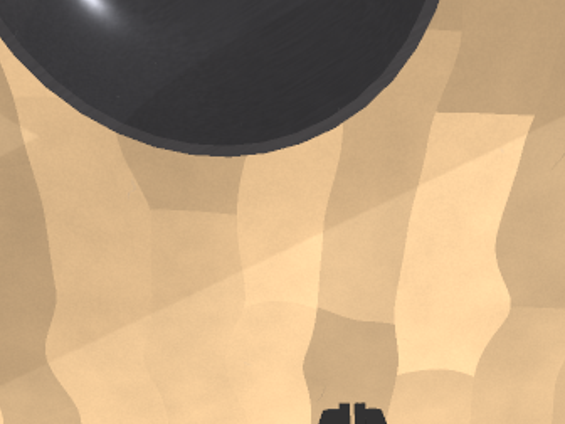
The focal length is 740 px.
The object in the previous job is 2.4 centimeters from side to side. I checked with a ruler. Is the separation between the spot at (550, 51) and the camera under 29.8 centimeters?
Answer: yes
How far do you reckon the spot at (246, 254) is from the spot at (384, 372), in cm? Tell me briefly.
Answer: A string stretched from the spot at (246, 254) to the spot at (384, 372) would measure 6.8 centimeters.
